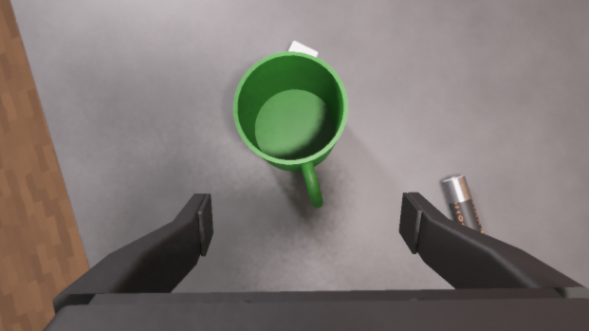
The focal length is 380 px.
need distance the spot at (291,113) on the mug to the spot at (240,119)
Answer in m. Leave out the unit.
0.095
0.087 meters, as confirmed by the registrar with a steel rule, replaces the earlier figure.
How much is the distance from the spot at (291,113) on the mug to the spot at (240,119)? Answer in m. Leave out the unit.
0.087
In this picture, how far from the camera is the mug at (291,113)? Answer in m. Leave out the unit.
0.34
